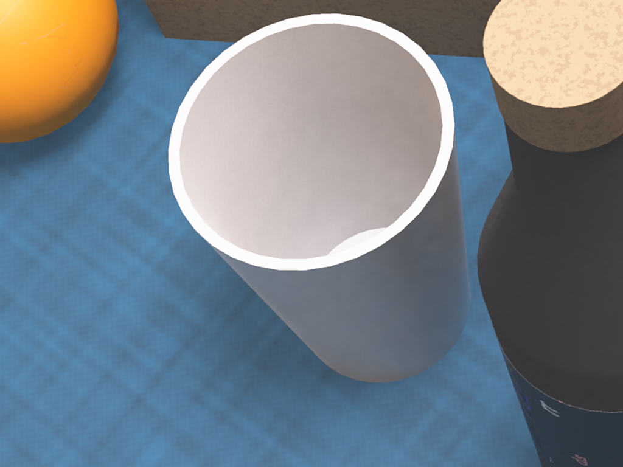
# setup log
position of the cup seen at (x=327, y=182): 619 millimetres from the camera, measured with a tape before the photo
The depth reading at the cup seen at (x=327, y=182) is 619 millimetres.
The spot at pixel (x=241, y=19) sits 683 millimetres from the camera.
